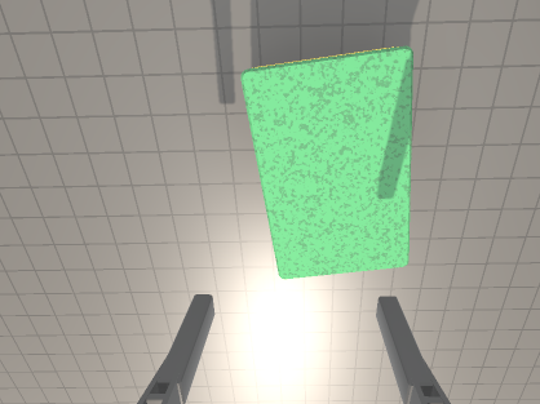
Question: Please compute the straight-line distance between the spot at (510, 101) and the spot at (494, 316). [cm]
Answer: 14 cm

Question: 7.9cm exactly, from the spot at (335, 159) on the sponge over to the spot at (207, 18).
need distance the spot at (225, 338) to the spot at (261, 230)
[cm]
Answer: 8.7 cm

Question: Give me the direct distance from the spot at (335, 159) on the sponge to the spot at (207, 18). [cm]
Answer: 7.9 cm

